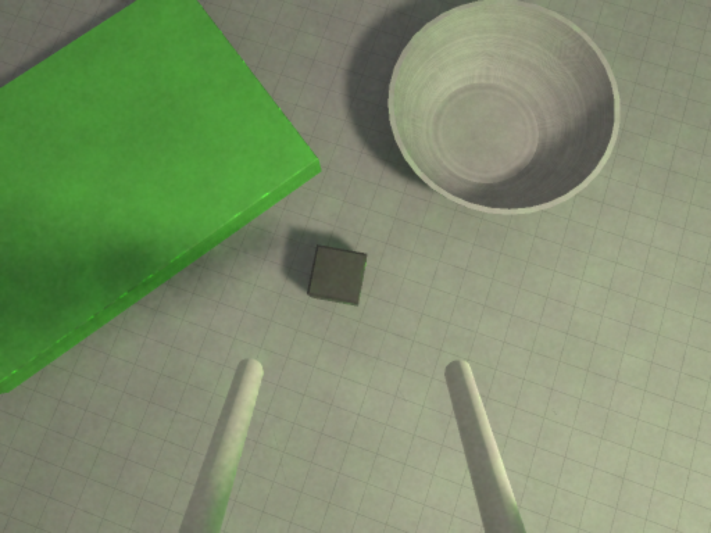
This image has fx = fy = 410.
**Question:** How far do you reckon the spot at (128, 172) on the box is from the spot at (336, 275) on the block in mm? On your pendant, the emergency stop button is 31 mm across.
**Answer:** 141 mm

